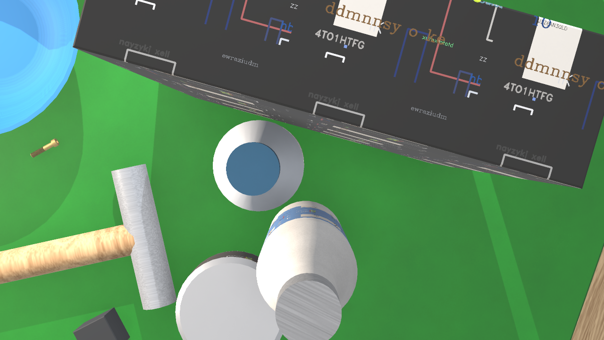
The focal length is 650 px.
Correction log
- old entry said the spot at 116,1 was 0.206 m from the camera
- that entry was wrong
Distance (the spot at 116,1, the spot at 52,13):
0.305 m.
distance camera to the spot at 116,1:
0.238 m.
